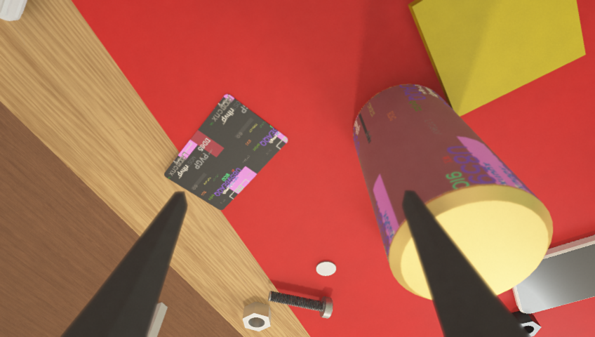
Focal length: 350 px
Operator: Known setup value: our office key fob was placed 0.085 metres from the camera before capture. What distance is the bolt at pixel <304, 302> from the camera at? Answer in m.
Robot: Approx. 0.33 metres.
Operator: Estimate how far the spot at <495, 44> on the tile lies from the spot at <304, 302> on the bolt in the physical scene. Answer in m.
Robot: Approx. 0.258 metres.
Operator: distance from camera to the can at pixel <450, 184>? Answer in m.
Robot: Approx. 0.135 metres.
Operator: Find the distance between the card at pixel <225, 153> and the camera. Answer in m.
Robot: Approx. 0.257 metres.
